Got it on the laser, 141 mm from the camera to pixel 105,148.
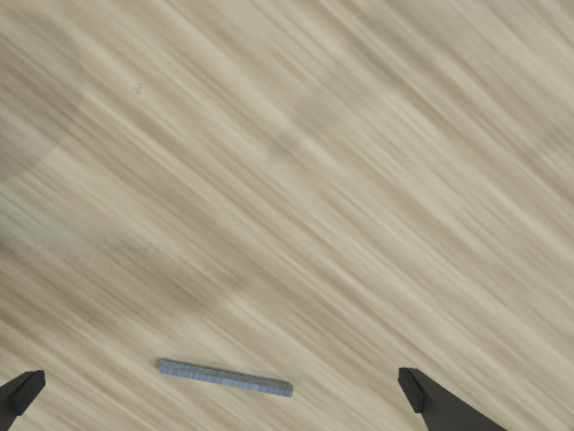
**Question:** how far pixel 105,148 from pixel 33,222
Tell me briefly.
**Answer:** Straight line: 35 mm.

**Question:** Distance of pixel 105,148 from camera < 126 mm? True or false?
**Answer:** false

